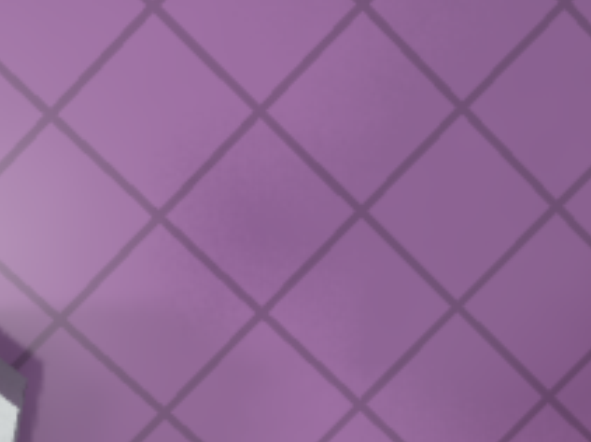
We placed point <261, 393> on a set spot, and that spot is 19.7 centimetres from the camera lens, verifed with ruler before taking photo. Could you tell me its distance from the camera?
19.7 centimetres

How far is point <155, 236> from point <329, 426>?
4.5 centimetres

